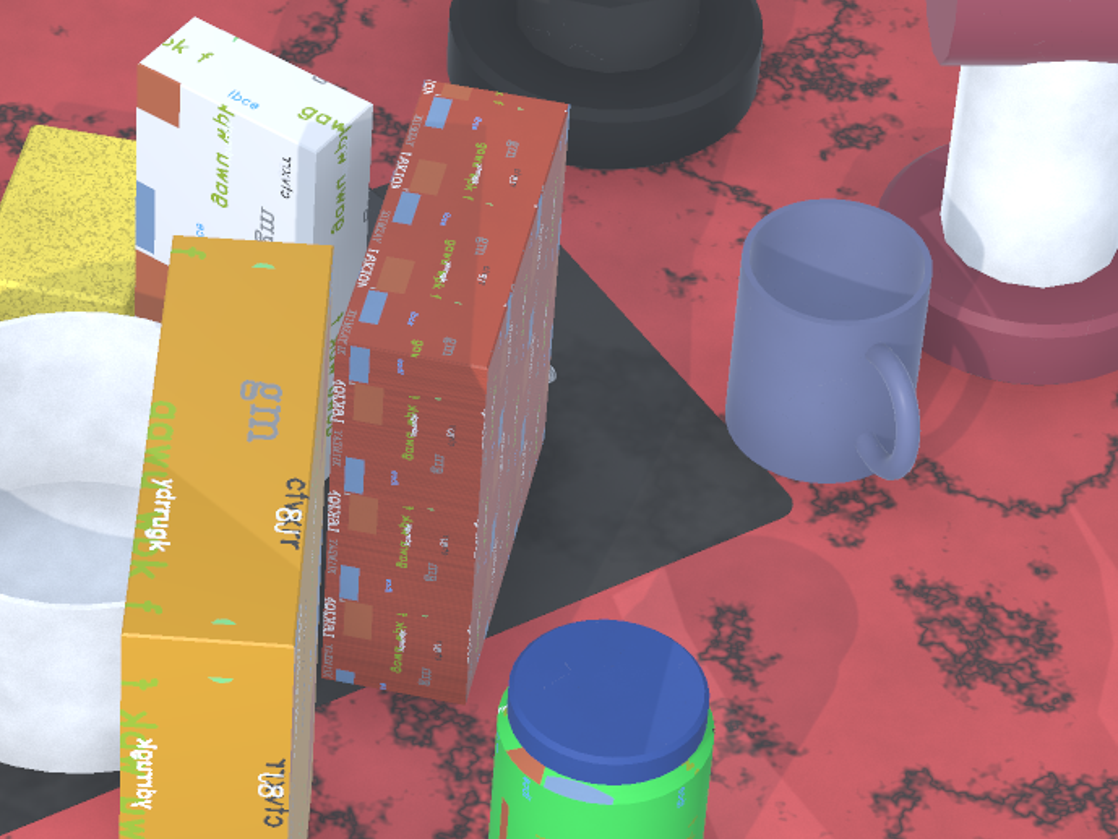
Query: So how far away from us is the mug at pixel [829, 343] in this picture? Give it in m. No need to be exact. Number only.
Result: 2.3
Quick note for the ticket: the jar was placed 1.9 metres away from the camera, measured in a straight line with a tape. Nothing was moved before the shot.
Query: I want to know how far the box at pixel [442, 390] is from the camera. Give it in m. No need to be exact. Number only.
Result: 2
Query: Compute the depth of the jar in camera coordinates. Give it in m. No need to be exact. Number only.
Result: 1.9
